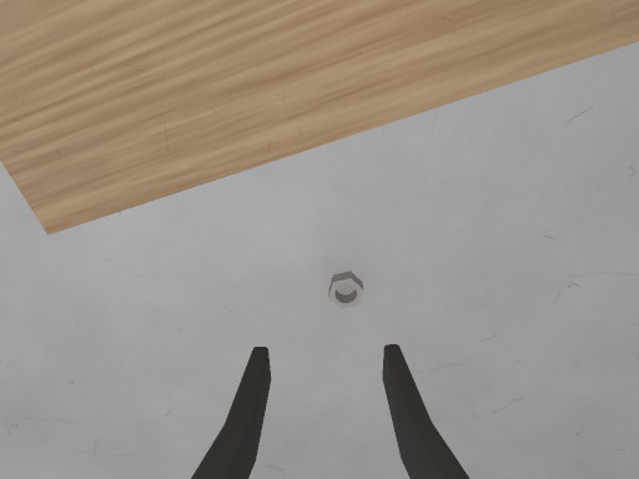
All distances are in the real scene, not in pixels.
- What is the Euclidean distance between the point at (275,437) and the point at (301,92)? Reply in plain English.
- 169 mm
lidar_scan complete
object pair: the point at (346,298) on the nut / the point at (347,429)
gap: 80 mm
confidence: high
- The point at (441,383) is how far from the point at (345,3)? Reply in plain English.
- I get 161 mm.
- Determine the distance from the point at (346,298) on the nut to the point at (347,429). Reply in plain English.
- It comes to 80 mm.
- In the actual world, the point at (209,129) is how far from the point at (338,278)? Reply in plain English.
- 75 mm
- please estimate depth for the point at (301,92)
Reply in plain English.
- Depth: 115 mm.
